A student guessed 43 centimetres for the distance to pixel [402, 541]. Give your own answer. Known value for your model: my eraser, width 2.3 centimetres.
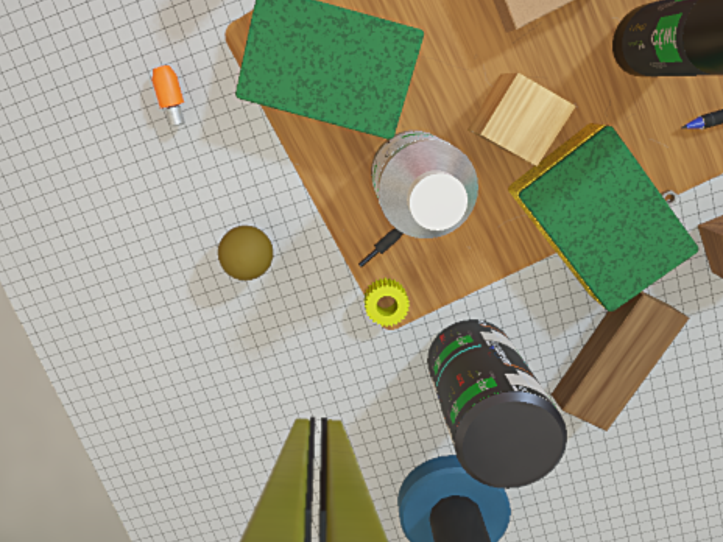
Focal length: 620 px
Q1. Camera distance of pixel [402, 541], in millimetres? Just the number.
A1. 536

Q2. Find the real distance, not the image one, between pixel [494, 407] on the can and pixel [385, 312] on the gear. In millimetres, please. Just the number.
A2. 125

